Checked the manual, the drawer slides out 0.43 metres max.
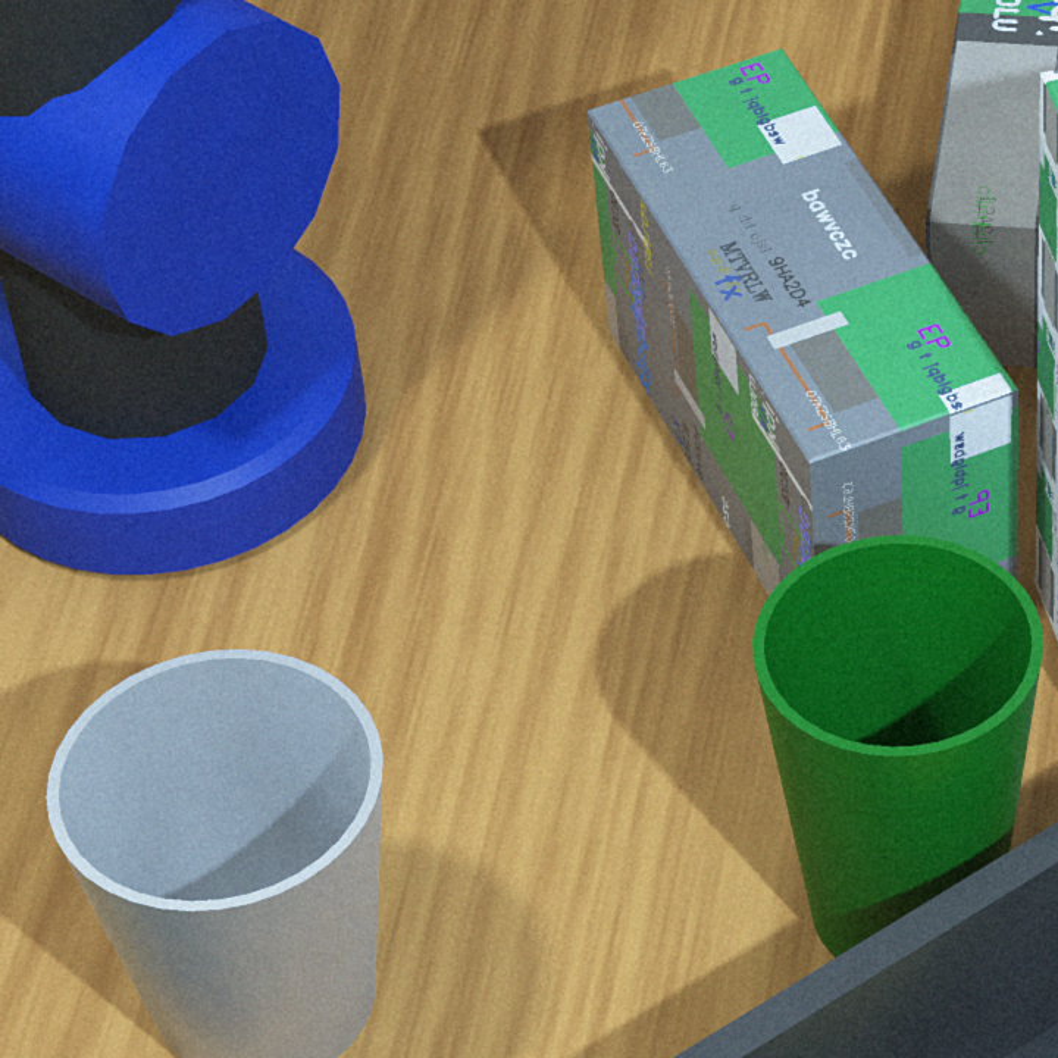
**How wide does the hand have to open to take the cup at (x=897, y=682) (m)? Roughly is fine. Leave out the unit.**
0.07

